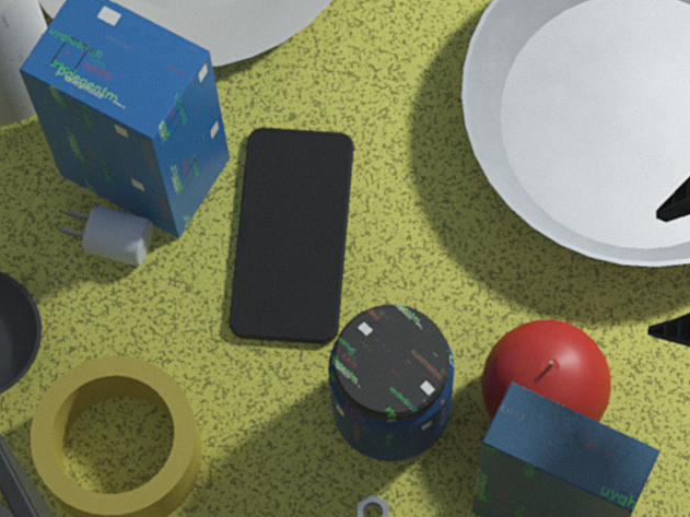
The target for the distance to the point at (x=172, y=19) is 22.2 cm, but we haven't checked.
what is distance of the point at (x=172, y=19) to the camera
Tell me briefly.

I'd estimate 147.5 cm.

